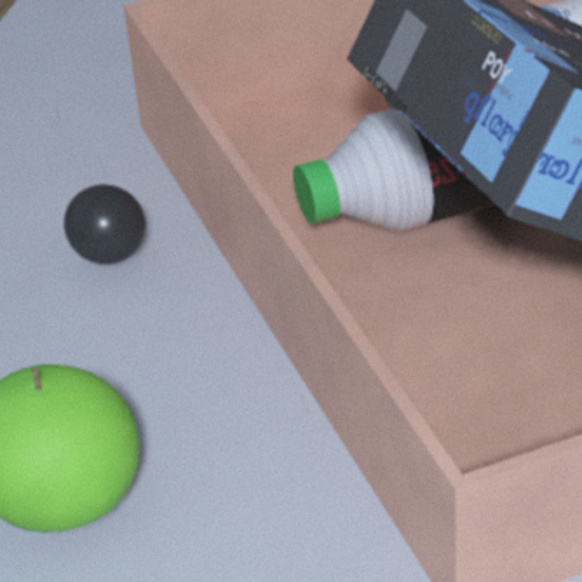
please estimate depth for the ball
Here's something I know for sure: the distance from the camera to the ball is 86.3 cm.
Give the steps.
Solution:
Distance ≈ 86.3 cm (your figure)
So the depth is 86.3 cm.
